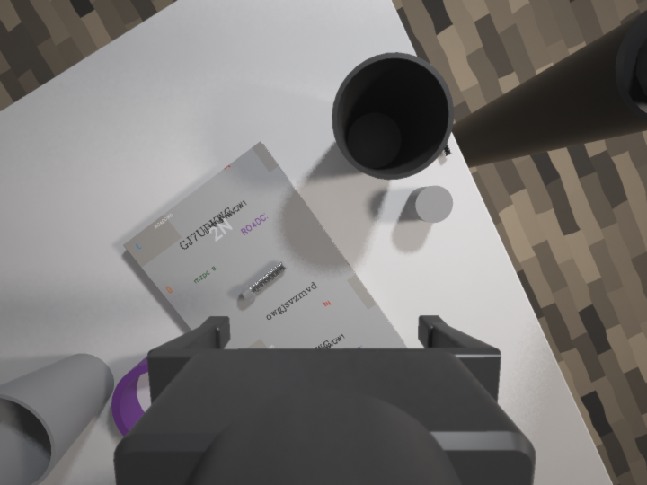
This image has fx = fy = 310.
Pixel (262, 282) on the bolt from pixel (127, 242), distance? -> The 3D distance between pixel (262, 282) on the bolt and pixel (127, 242) comes to 122 mm.
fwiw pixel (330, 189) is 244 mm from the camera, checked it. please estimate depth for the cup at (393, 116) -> The camera sees the cup at (393, 116) at a depth of 227 mm.
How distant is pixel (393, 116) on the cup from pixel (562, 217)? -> The distance from pixel (393, 116) on the cup to pixel (562, 217) is 944 mm.
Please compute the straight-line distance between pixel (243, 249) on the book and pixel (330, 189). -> The Euclidean distance from pixel (243, 249) on the book to pixel (330, 189) measures 83 mm.
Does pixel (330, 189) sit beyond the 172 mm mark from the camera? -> yes
